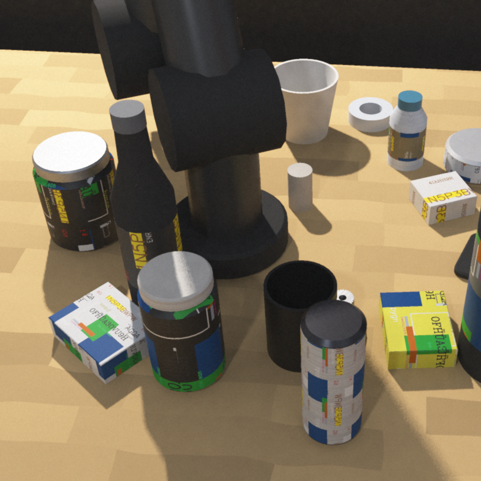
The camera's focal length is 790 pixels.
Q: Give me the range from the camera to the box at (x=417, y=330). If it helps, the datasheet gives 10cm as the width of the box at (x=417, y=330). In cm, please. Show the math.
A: Physical span = 10.0 cm (your figure)
Edges: (382, 331), (452, 328)
Span in the image = √((452 − 382)² + (331 − 328)²) = 70 px
Distance = focal length × physical span ÷ span in the image = 790 × 10.0 ÷ 70 = 112.9 cm
